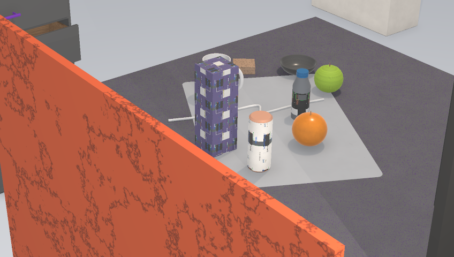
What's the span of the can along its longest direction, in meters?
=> 0.14
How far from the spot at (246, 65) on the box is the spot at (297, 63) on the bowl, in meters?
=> 0.16
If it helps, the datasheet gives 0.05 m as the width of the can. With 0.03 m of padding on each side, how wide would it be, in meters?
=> 0.11
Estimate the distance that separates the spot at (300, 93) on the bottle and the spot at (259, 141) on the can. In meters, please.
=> 0.26
